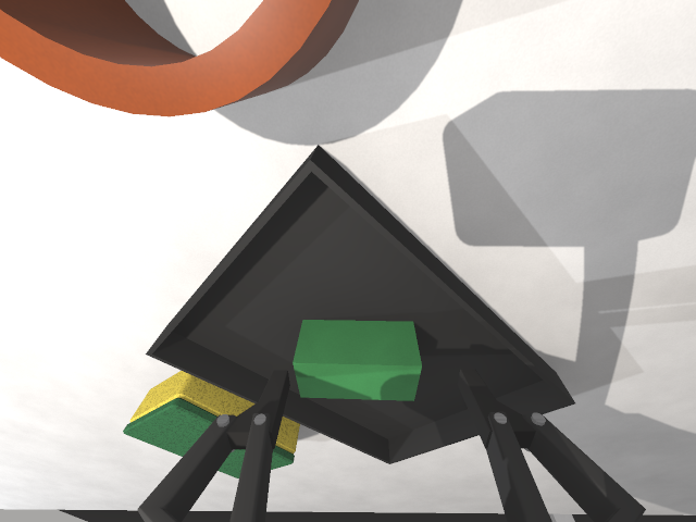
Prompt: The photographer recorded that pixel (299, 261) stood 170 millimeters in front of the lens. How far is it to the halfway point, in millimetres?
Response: 85 millimeters

